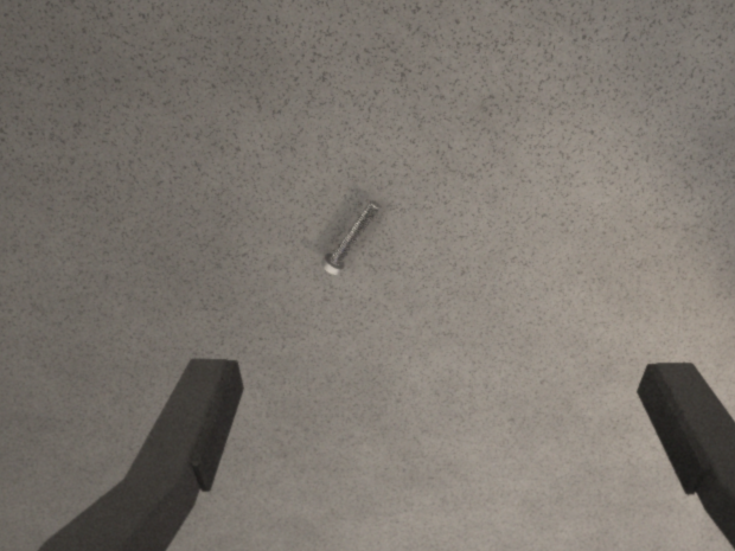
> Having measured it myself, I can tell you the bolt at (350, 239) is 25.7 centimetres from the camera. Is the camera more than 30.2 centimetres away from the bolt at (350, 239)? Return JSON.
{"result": false}
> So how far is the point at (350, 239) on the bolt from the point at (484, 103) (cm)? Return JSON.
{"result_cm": 8.9}
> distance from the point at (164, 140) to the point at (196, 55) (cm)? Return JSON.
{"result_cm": 4.2}
